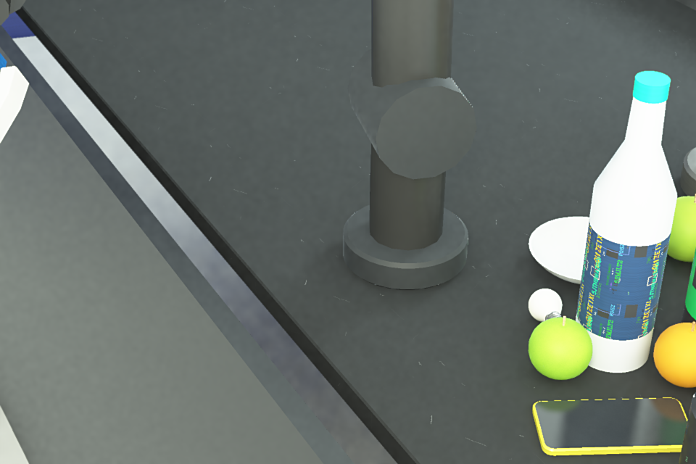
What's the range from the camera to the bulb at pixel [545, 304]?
125.8 cm.
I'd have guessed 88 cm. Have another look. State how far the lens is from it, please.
Roughly 125.8 cm from the viewpoint.
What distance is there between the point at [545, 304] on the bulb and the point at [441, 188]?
~16.7 cm
